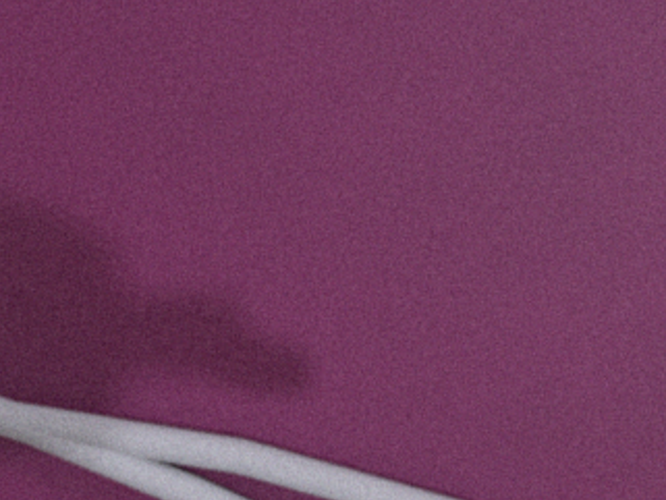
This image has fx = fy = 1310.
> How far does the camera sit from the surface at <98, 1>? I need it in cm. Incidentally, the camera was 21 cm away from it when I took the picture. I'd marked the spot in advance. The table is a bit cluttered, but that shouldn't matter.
21 centimetres
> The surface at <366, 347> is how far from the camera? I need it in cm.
22 centimetres
